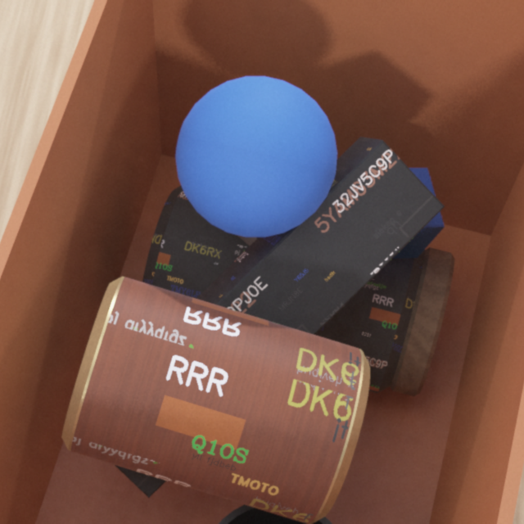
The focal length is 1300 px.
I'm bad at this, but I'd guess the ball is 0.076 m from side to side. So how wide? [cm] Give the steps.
Depth ≈ 52.8 cm
Edge pixels: (176, 156), (336, 156)
Span in the image = 336 - 176 = 160 px
Real span = depth × span in the image / focal length = 52.8 × 160 / 1300 = 6.5 cm
